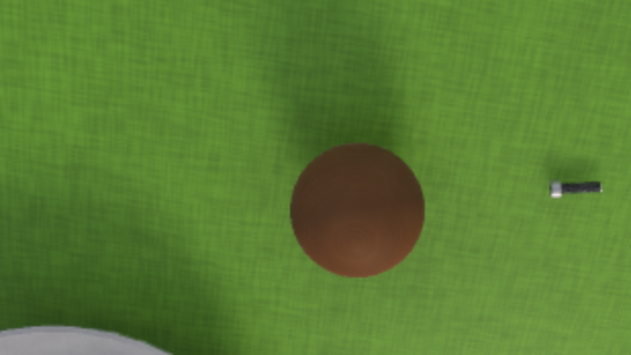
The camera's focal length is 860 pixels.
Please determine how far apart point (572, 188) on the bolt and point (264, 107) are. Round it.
Estimated: 13 centimeters.
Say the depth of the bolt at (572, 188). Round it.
Around 35 centimeters.
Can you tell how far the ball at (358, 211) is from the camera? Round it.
That's 32 centimeters.
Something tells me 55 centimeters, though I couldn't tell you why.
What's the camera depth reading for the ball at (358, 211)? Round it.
Estimated at 32 centimeters.
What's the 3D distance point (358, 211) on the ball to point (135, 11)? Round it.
It comes to 12 centimeters.
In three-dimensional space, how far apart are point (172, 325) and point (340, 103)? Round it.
Estimated: 14 centimeters.
